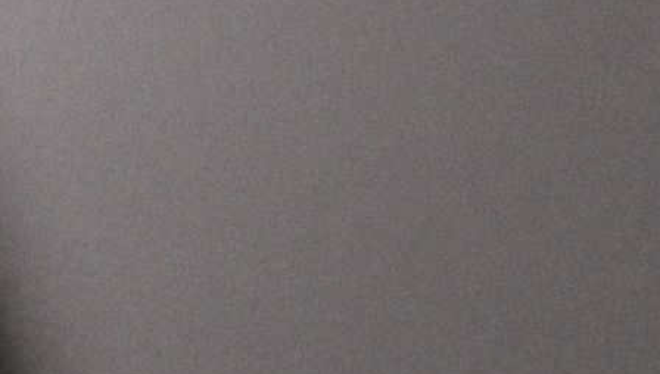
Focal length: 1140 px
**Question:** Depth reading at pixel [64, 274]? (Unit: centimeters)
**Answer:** 28.3 centimetres

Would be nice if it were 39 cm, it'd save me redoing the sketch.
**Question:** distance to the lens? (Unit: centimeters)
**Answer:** 28.3 centimetres

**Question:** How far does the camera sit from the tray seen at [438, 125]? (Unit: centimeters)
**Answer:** 26.3 centimetres

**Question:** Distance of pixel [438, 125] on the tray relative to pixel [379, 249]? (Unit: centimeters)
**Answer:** 3.3 centimetres

